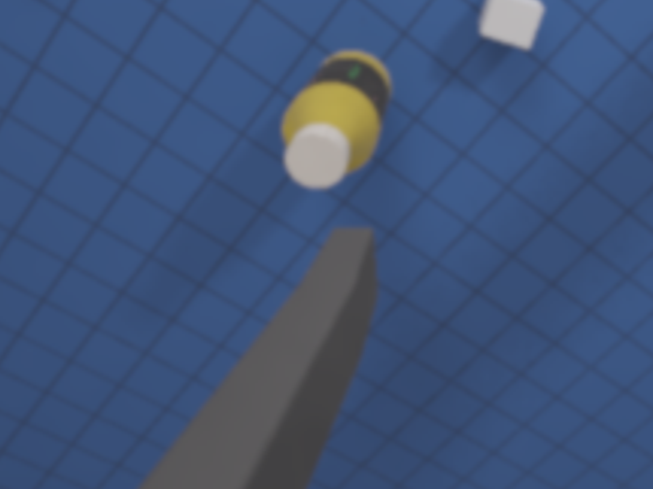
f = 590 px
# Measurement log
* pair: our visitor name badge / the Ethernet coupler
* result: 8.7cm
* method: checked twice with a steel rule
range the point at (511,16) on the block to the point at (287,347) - 28.9cm
